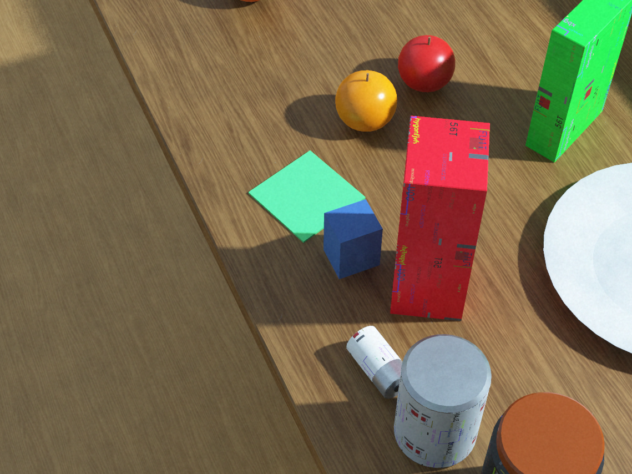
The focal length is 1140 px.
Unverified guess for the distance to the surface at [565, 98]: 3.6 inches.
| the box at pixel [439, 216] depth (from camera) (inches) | 37.8 |
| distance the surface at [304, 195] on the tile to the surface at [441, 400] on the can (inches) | 13.2 |
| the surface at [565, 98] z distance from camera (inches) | 44.6 |
